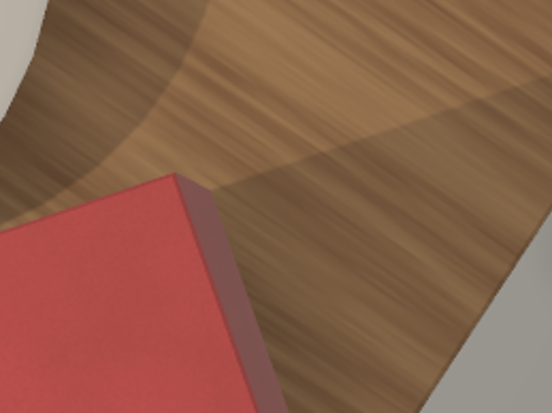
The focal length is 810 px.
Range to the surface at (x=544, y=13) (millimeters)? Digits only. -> 242
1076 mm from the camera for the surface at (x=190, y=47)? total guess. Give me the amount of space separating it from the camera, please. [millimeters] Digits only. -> 245
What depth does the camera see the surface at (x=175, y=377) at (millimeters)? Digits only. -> 172
